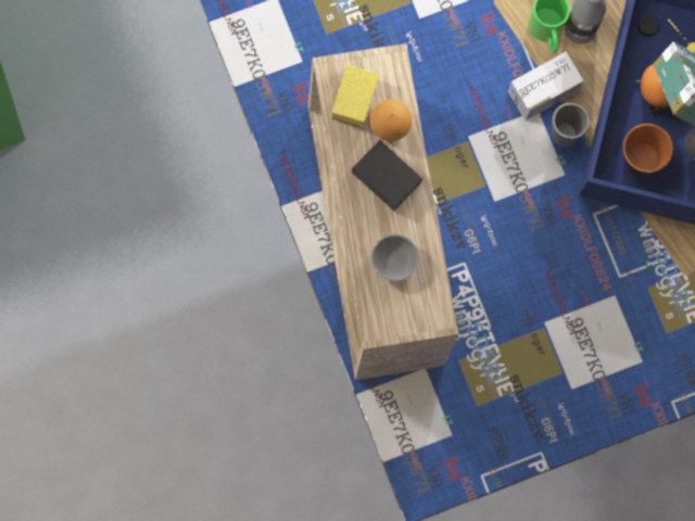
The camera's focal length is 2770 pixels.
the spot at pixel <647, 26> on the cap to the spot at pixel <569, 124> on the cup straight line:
0.23 metres
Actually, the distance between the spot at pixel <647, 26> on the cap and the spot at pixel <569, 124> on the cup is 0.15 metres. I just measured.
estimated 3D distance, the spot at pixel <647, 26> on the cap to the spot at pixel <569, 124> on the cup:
0.15 metres
